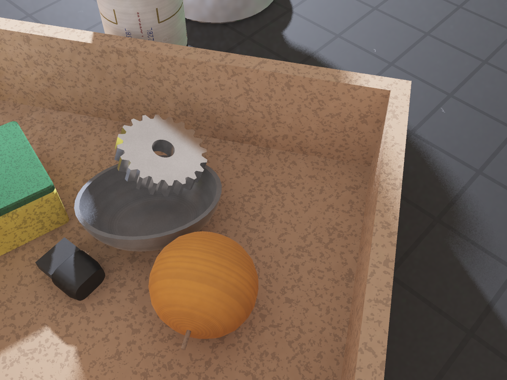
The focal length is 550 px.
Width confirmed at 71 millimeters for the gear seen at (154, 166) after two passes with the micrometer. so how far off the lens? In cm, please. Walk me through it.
Physical span: about 7.1 cm, as given
Opposite edges: (117, 137), (202, 173)
Span in pixels = sqrt((202 - 117)^2 + (173 - 137)^2) = 92 px
Distance = focal length * physical span / span in pixels = 550 * 7.1 / 92 = 42.4 cm
